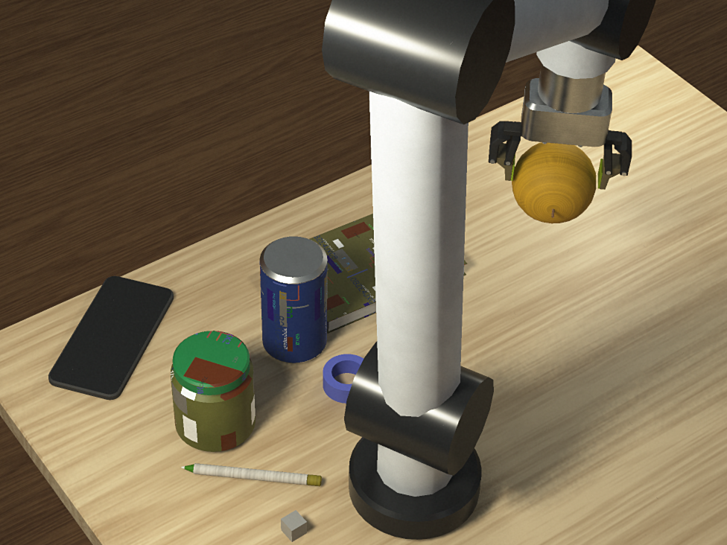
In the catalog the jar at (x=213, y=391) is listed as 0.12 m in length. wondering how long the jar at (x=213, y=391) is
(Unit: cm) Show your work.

Real size ≈ 12.0 cm (from the question)
So the length is 12.0 cm.
